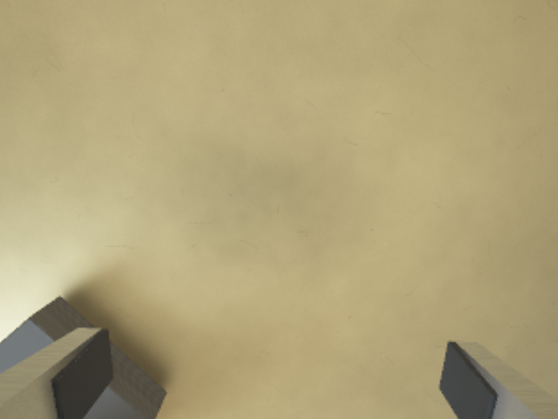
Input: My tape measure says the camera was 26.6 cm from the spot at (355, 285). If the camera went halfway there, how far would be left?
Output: 13.3 cm
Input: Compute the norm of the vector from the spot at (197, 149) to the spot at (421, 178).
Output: approx. 15.7 cm
